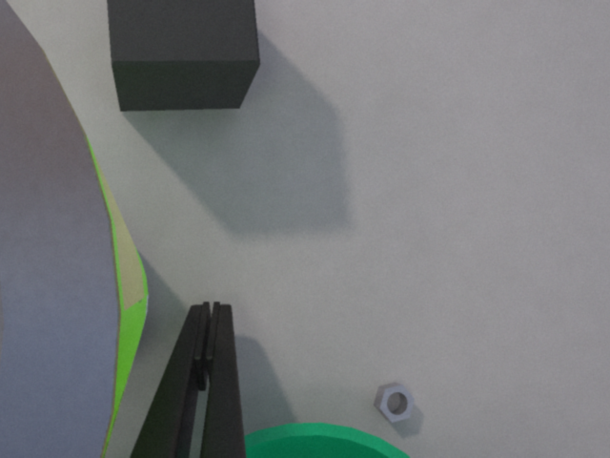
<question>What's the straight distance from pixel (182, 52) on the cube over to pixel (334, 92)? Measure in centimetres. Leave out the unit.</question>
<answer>5.9</answer>
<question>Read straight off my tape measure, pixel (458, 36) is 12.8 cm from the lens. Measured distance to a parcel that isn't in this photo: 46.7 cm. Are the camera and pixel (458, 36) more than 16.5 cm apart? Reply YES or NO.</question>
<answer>NO</answer>
